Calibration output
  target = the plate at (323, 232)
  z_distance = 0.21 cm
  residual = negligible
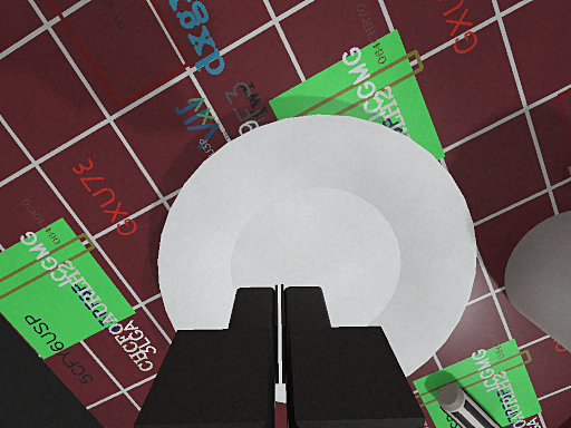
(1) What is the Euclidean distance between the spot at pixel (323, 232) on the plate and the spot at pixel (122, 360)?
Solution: 0.179 metres
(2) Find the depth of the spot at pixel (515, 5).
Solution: 0.176 metres
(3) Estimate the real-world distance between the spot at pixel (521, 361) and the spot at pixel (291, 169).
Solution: 0.233 metres
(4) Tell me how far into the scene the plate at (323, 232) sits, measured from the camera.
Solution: That 0.21 cm doesn't fit this picture. I'd estimate 0.207 metres.
